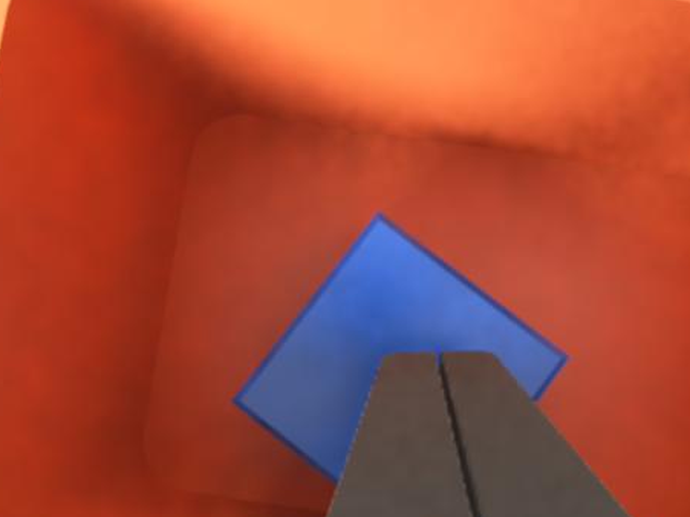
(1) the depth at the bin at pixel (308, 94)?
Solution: about 142 mm
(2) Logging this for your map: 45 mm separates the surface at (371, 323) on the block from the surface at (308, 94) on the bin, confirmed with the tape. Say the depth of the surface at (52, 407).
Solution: about 114 mm
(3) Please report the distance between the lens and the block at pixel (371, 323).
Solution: about 125 mm
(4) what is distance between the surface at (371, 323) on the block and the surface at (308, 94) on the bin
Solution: 45 mm
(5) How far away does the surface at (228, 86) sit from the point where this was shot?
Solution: about 146 mm
